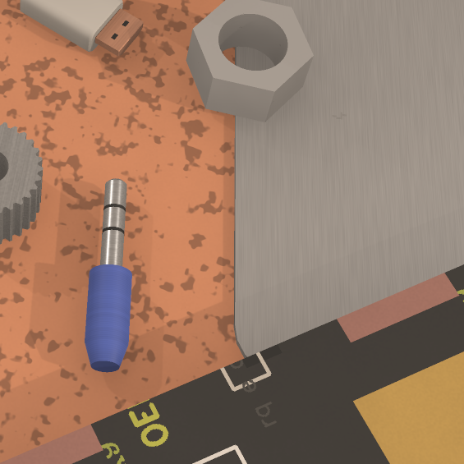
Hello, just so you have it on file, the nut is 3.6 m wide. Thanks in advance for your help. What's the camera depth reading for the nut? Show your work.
3.6 m can't be right, so I'll go by the picture.
Physical size ≈ 3.6 cm
Endpoints: (190, 45), (307, 71)
Size in pixels = √((307 − 190)² + (71 − 45)²) = 120 px
Focal length ≈ 1390 px
Distance from the camera = focal length × physical size / size in pixels = 1390 × 3.6 / 120 = 41.7 cm
